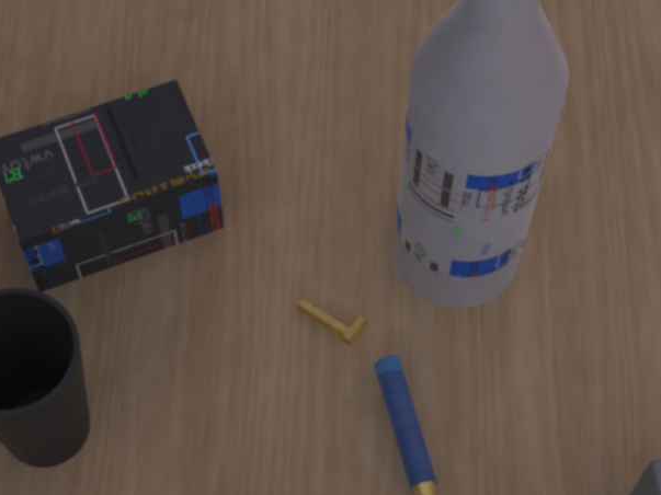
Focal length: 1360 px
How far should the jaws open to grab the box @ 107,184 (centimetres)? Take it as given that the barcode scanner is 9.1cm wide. 11.6
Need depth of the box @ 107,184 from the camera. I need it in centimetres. 76.9
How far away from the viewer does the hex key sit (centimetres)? 79.3
